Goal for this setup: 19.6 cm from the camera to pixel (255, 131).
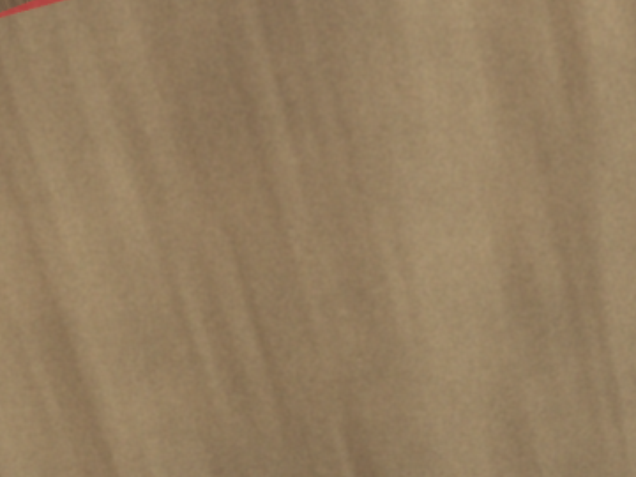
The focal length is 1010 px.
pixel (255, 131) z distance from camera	15.8 cm.
